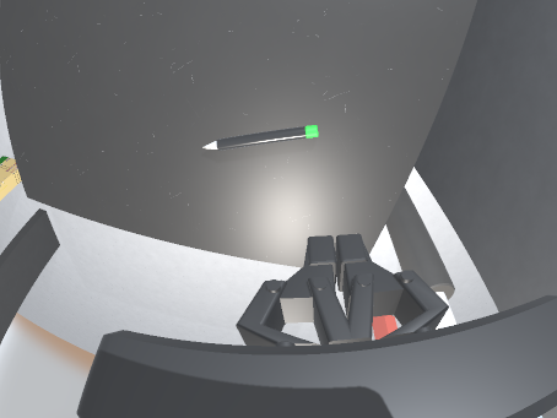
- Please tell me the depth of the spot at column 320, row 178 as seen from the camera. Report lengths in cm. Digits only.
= 33
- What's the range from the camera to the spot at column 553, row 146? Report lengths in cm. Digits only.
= 30.8
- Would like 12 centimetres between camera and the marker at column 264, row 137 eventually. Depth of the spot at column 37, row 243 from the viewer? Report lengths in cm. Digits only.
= 141.6
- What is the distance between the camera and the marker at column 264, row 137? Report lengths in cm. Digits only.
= 28.9
